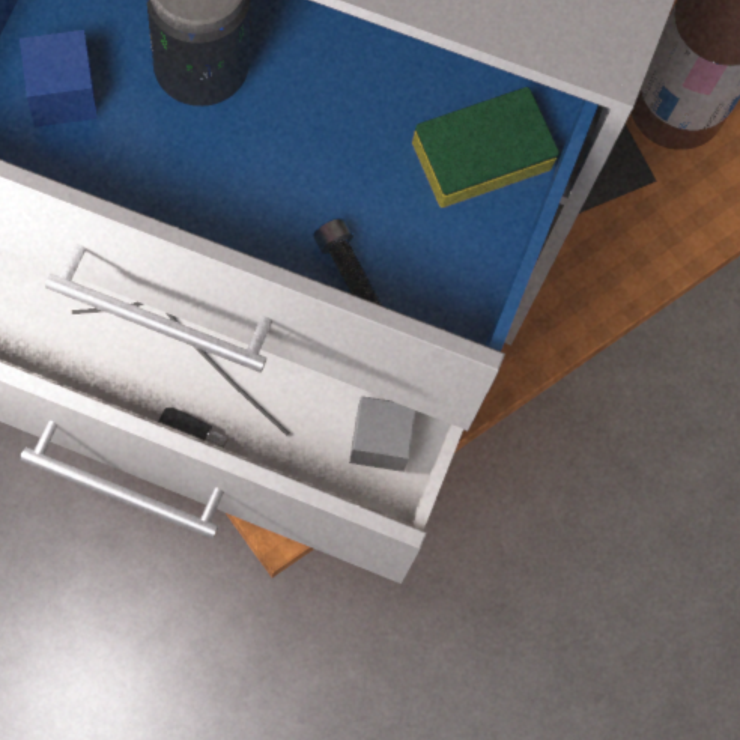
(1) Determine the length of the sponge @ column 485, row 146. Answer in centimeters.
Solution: About 9 cm.
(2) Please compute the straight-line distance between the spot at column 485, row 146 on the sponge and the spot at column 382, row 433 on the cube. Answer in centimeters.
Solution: Looks like 22 cm.
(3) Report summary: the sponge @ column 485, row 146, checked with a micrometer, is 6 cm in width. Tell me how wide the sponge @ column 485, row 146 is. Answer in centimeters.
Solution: You said it's 6 cm.
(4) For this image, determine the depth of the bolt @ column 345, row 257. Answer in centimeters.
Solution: It's 104 cm away.
